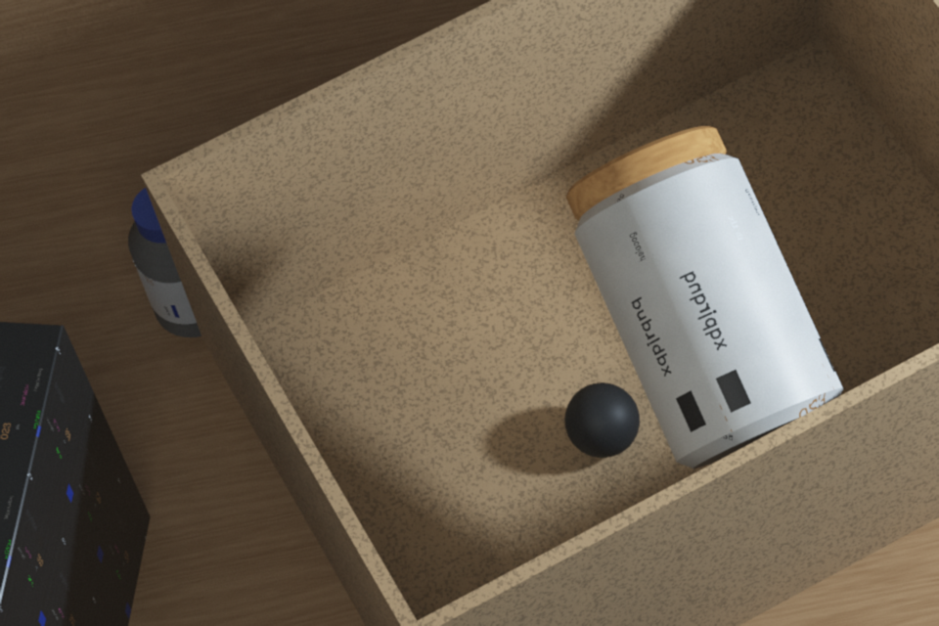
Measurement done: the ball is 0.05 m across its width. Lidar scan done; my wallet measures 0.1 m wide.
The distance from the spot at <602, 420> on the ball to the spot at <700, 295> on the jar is 0.23 m.
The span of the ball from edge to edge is 0.05 m.
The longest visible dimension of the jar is 0.19 m.
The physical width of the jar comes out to 0.11 m.
